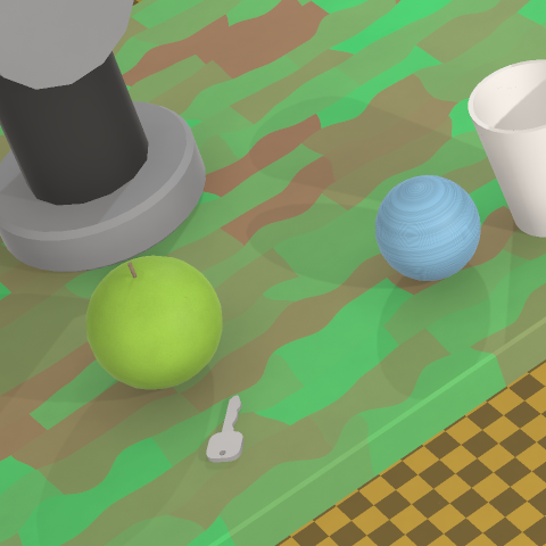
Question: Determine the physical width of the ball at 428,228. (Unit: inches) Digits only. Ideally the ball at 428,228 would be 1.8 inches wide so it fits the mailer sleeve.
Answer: 2.5

